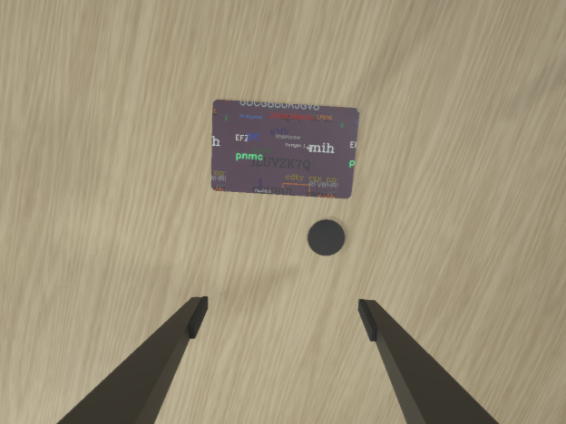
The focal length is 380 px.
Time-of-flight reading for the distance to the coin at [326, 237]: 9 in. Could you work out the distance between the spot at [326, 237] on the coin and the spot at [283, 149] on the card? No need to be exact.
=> 2 in.
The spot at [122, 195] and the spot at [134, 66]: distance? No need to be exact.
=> 3 in.
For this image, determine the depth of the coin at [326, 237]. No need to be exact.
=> 9 in.
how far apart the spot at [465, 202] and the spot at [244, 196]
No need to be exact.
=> 5 in.
